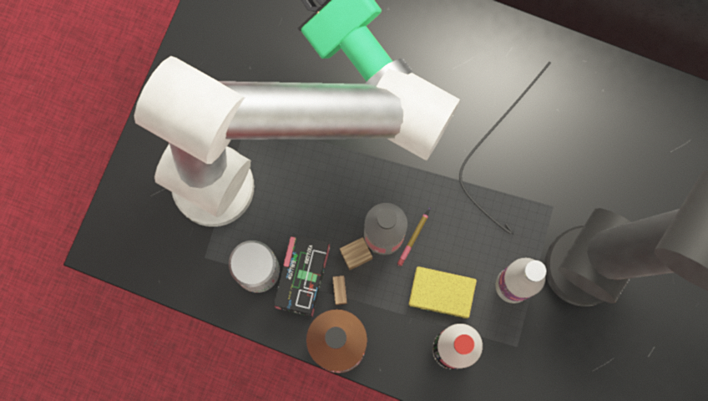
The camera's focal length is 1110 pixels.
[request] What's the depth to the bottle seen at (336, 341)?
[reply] roughly 1.53 metres
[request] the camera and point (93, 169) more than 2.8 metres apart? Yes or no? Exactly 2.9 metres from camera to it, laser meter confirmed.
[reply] yes
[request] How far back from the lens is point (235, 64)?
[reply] roughly 2.04 metres
